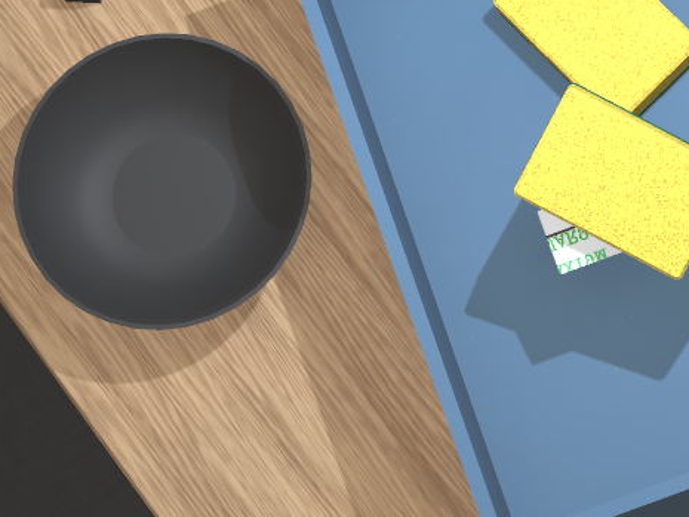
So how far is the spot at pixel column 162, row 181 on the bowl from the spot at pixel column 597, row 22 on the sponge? 0.28 m
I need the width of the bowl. 0.18 m
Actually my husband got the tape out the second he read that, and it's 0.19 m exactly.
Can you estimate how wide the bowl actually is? 0.19 m
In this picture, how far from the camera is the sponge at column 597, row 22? 4.62 m
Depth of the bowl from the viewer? 4.66 m
